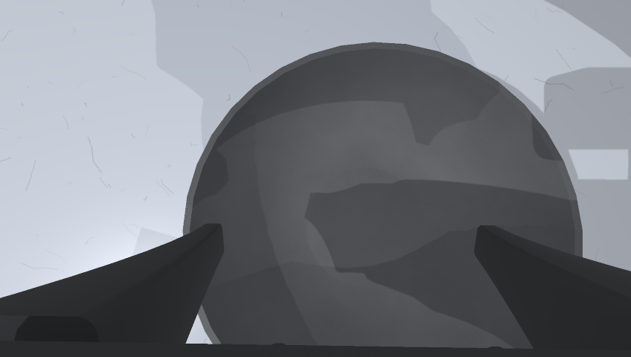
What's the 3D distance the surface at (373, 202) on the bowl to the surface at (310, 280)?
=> Going straight from the surface at (373, 202) on the bowl to the surface at (310, 280) covers 5.6 centimeters.
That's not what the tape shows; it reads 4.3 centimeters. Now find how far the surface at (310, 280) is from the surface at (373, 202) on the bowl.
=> The straight-line distance between the surface at (373, 202) on the bowl and the surface at (310, 280) is 4.3 centimeters.
